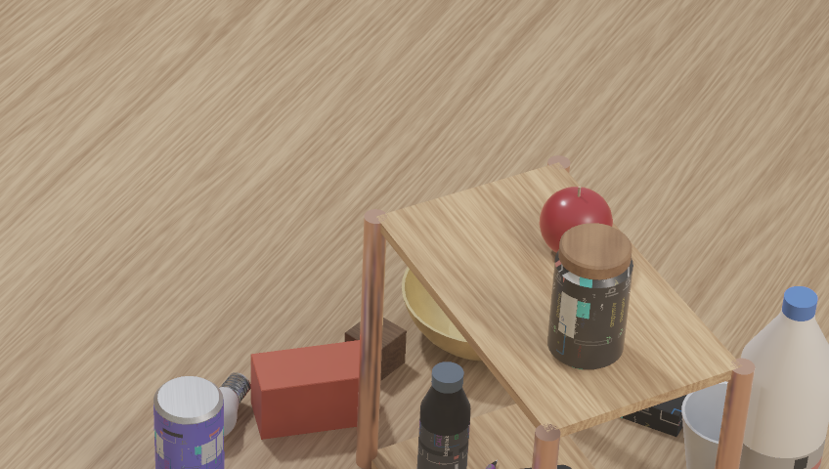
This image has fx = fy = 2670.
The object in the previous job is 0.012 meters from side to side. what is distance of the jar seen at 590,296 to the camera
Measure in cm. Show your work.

Actual size: about 6.5 cm
Edge pixels: (552, 292), (628, 301)
Size in the image = sqrt((628 - 552)^2 + (301 - 292)^2) = 77 px
Depth = focal length * actual size / size in the image = 2670 * 6.5 / 77 = 225.4 cm
